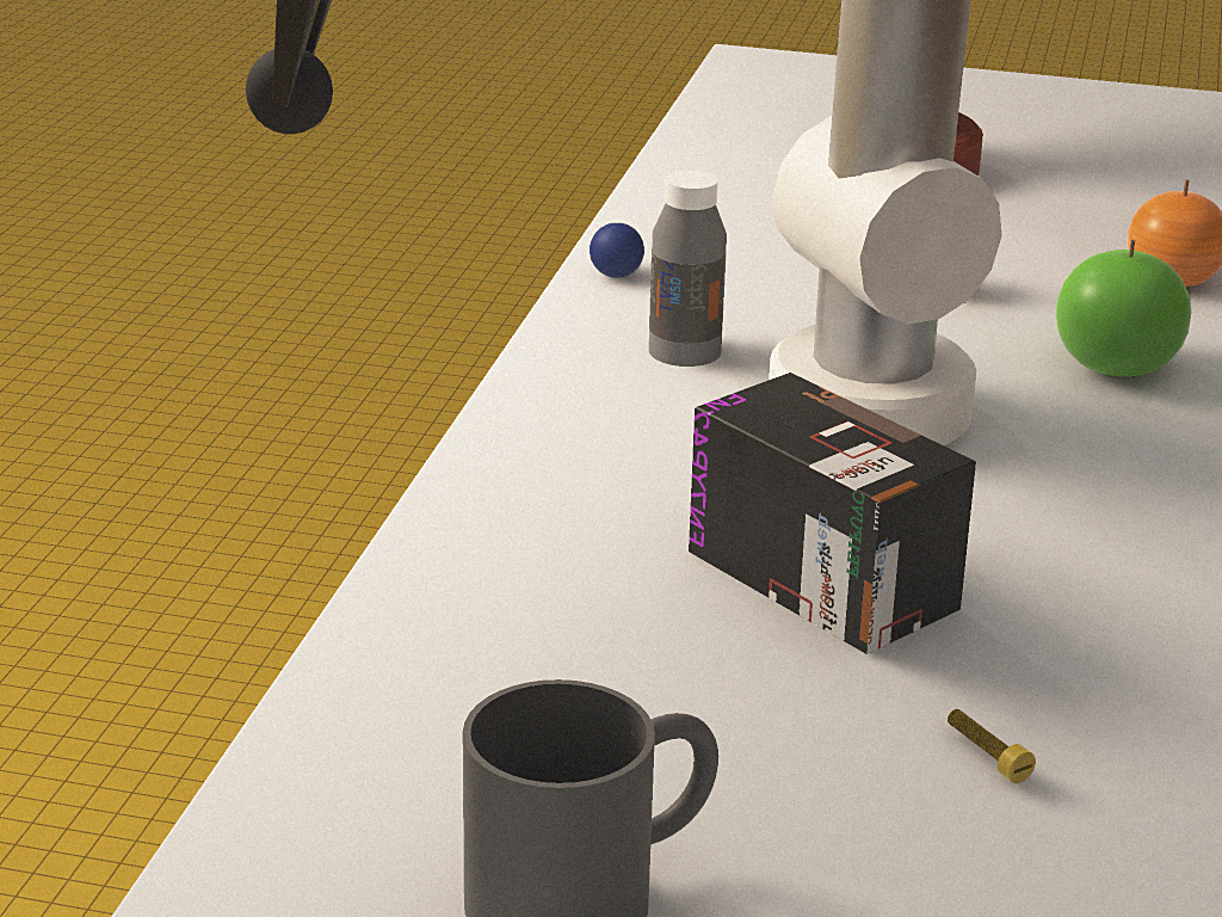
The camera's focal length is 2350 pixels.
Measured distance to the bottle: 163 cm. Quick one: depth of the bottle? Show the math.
Distance from the camera ~ 163.0 cm (your figure)
So the depth is 163.0 cm.
